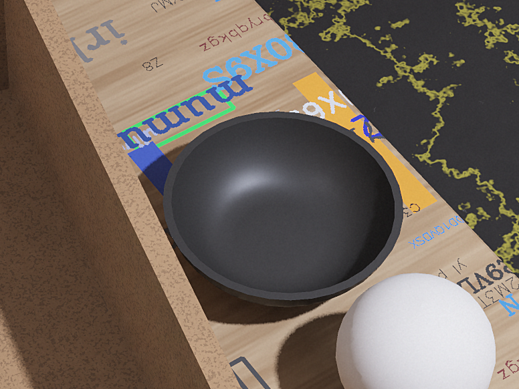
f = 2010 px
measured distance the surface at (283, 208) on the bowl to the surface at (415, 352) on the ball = 10.9 centimetres.
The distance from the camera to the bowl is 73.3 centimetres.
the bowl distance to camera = 73.3 centimetres.
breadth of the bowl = 8.4 centimetres.
